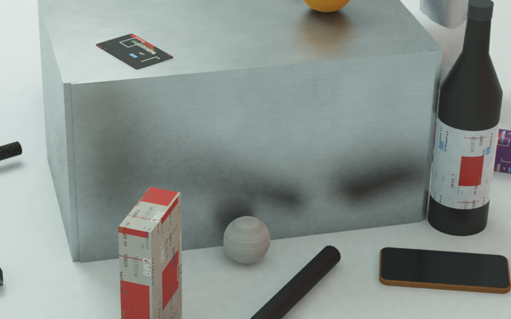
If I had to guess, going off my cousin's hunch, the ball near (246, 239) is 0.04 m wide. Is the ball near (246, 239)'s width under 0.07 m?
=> yes
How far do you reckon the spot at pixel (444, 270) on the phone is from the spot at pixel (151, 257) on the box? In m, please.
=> 0.4 m
